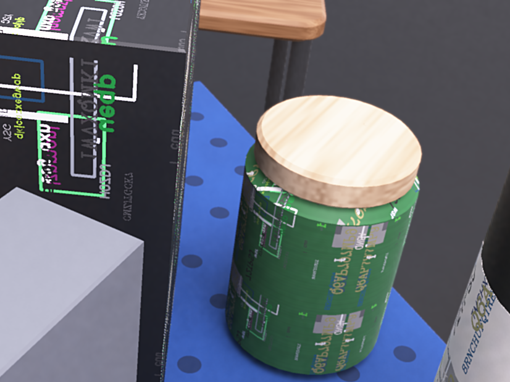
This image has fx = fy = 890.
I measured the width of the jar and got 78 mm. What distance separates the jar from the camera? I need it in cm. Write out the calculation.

Physical span = 7.8 cm (as stated)
Edges: (236, 224), (403, 246)
Span in the image = √((403 − 236)² + (246 − 224)²) = 168 px
Distance from the camera = focal length × physical span ÷ span in the image = 890 × 7.8 ÷ 168 = 41.3 cm
